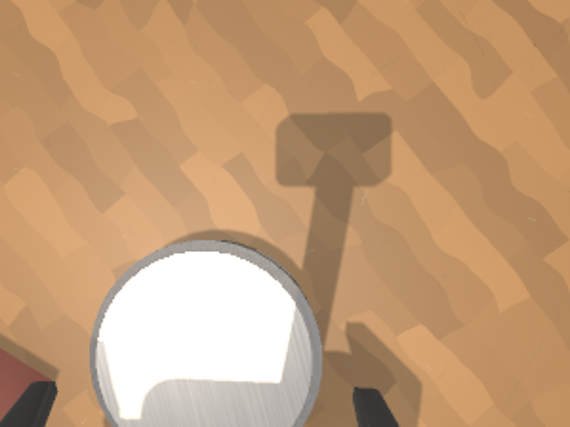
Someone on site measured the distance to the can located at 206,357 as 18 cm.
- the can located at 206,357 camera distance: 18 cm
